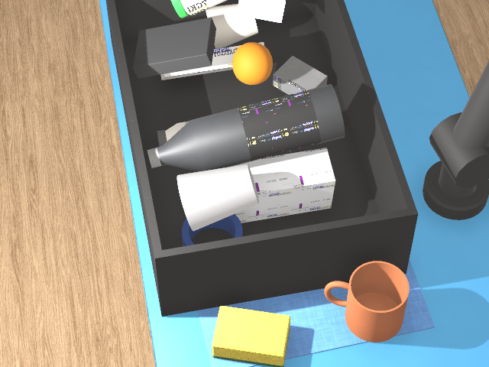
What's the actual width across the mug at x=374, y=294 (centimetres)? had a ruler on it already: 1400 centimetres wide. That 1400 centimetres doesn't fit this picture. I'd estimate 12 centimetres.
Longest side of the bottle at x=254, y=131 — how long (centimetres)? 31 centimetres.
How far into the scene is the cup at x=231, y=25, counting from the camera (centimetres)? 211 centimetres.
